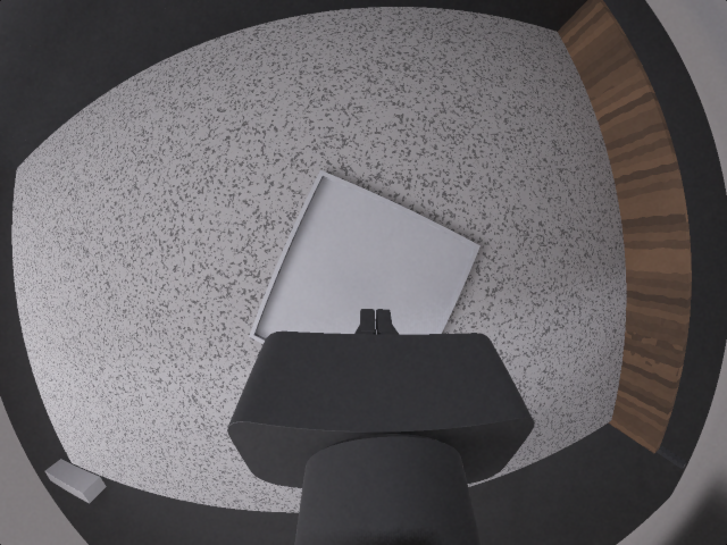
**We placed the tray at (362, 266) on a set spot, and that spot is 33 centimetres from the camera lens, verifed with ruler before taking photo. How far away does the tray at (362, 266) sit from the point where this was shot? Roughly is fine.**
33 centimetres

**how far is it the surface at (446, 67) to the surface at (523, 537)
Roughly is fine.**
232 centimetres

